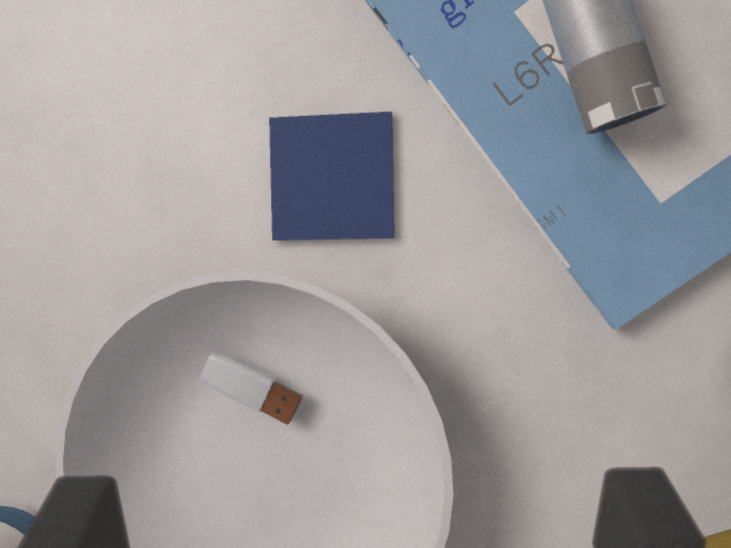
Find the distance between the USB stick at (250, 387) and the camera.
260 mm or so.
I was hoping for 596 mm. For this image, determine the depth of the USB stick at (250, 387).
The USB stick at (250, 387) sits about 260 mm away.
